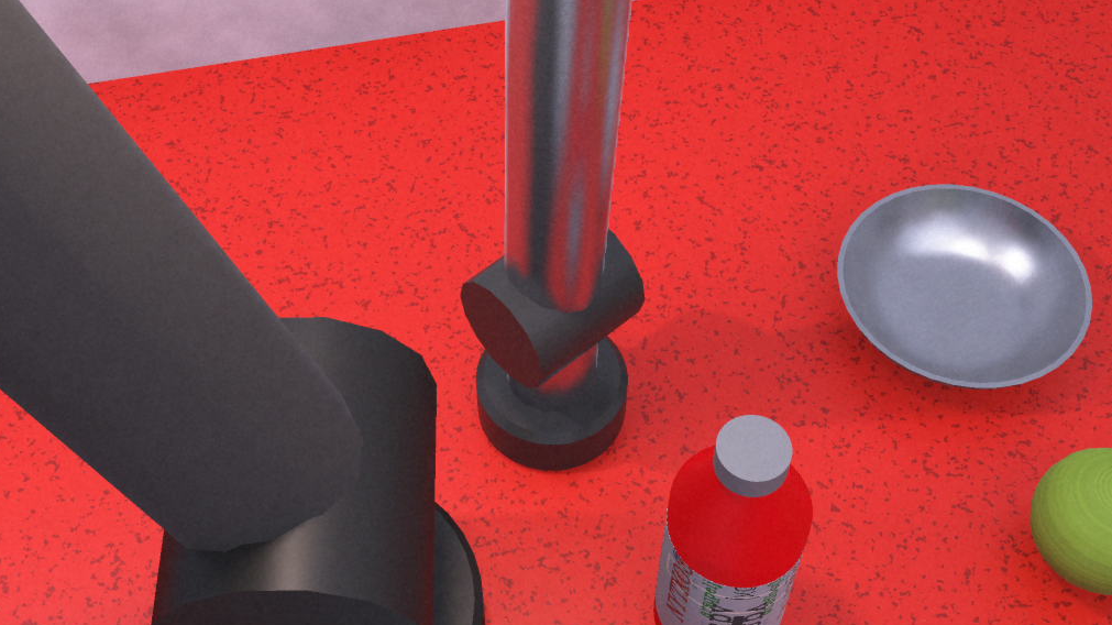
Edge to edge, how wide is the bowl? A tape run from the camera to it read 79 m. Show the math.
79 m can't be right, so I'll go by the picture.
Distance from the camera ≈ 79.2 cm
Edge pixels: (838, 255), (1089, 318)
Span in pixels = sqrt((1089 - 838)^2 + (318 - 255)^2) = 259 px
Focal length ≈ 1480 px
Physical span = distance from the camera * span in pixels / focal length = 79.2 * 259 / 1480 = 13.9 cm
